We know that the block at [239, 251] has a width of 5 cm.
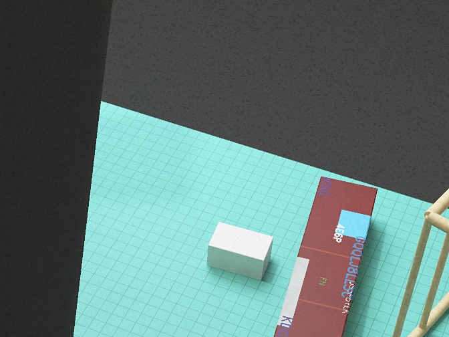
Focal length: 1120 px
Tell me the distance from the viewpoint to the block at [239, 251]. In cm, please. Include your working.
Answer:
Physical size ~ 5.0 cm, as given
Endpoints: (210, 242), (269, 259)
Apparent size = sqrt((269 - 210)**2 + (259 - 242)**2) = 61 px
Distance from the camera = focal length * physical size / apparent size = 1120 * 5.0 / 61 = 91.8 cm
